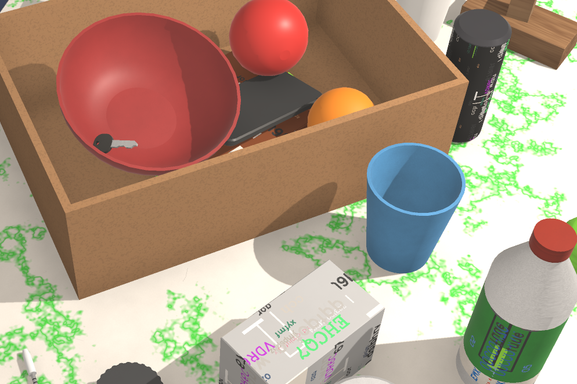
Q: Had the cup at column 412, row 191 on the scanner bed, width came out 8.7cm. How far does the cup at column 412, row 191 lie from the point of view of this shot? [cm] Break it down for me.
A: Real size = 8.7 cm (your figure)
Edges: (367, 207), (455, 208)
Apparent size = sqrt((455 - 367)**2 + (208 - 207)**2) = 88 px
Focal length ~ 980 px
Distance from the camera = focal length * real size / apparent size = 980 * 8.7 / 88 = 96.9 cm
